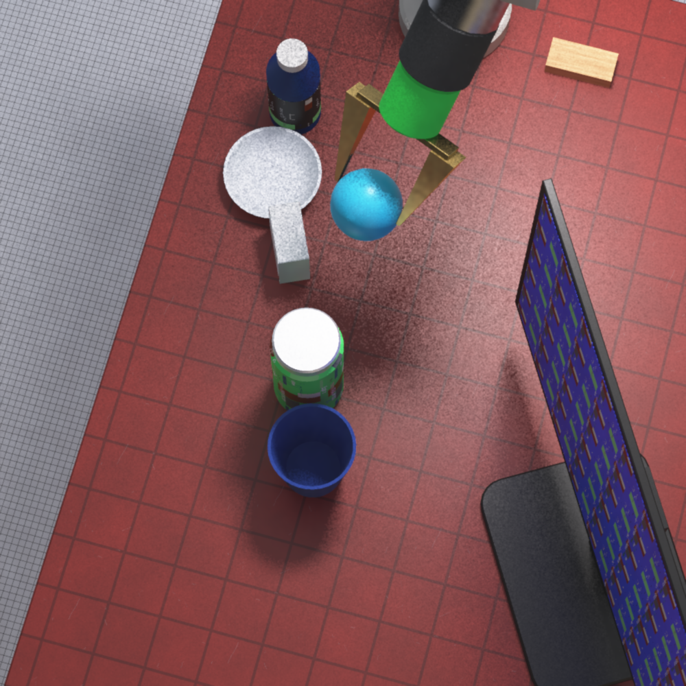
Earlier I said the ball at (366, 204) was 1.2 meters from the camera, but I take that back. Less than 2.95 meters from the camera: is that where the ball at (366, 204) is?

yes

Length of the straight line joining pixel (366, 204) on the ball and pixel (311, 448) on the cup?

around 0.29 meters

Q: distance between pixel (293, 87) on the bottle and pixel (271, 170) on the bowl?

around 0.12 meters

